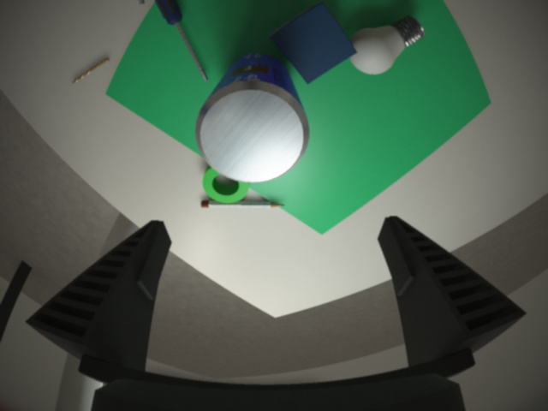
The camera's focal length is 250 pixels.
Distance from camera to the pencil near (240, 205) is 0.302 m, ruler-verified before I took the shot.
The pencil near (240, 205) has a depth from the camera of 0.302 m.
